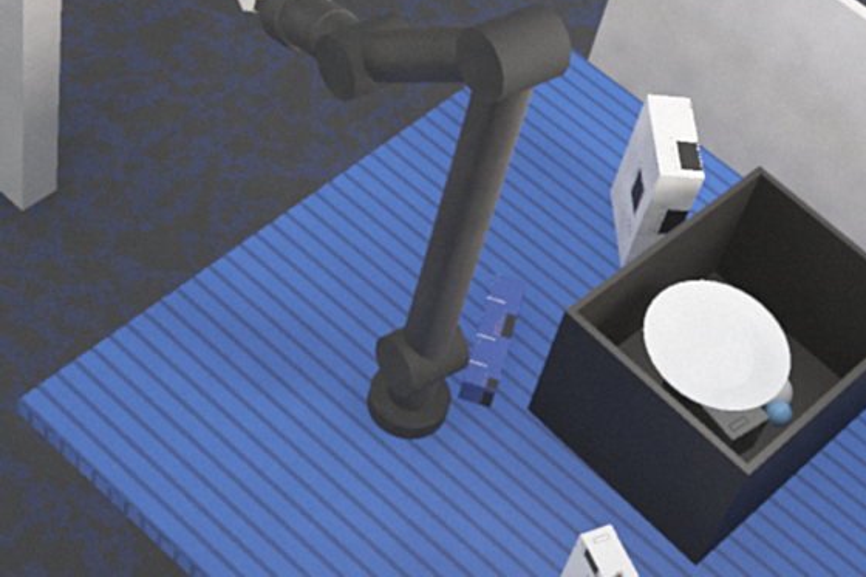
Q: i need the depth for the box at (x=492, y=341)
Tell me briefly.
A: Roughly 7.8 feet from the viewpoint.
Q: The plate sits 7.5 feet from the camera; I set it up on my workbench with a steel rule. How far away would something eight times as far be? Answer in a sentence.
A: Going by the figure you gave, it's 60 feet.
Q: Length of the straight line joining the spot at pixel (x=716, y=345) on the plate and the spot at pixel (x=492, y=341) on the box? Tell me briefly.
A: 1 foot
